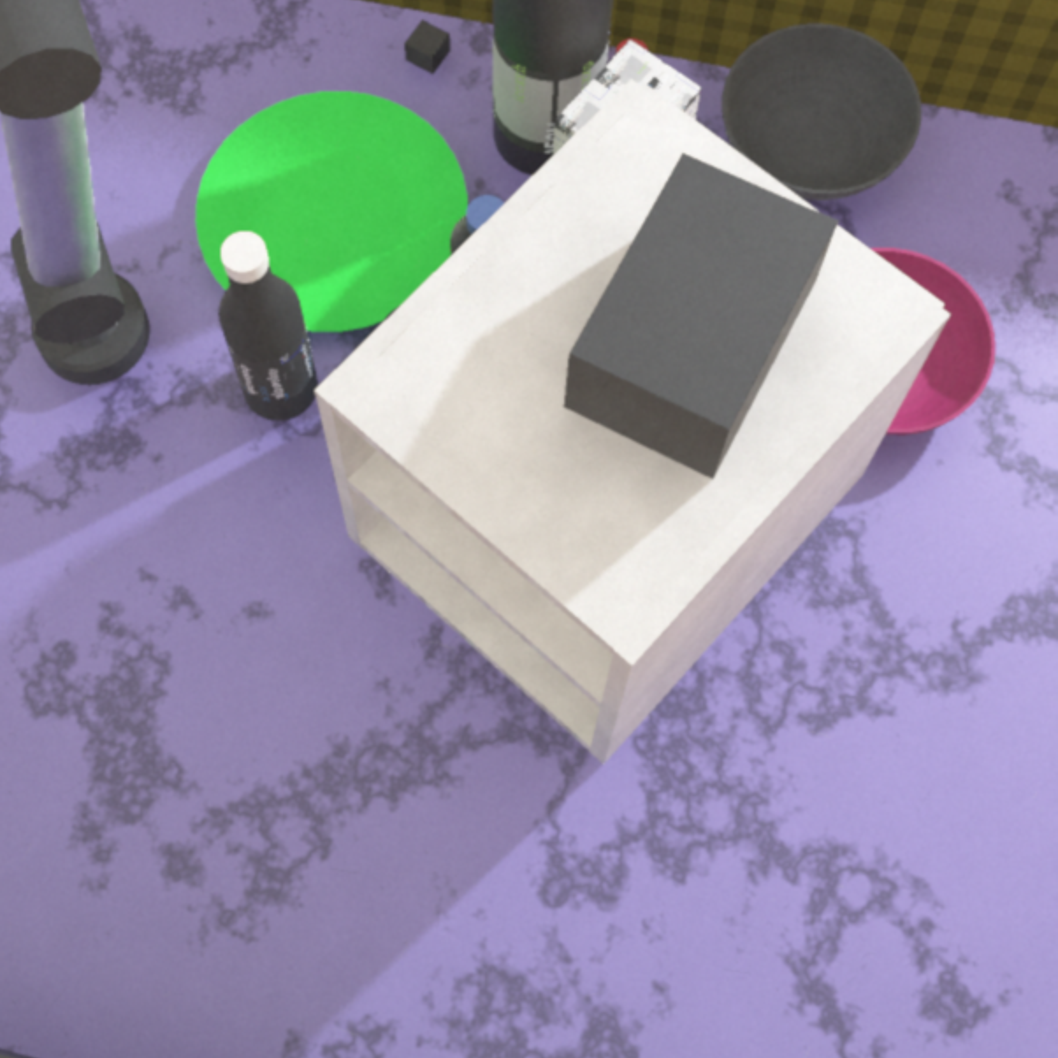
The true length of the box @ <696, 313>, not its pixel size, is 167 mm.
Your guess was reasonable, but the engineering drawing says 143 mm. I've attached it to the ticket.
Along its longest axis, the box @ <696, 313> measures 143 mm.
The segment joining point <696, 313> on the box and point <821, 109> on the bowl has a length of 455 mm.
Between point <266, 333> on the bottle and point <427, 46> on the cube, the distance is 308 mm.
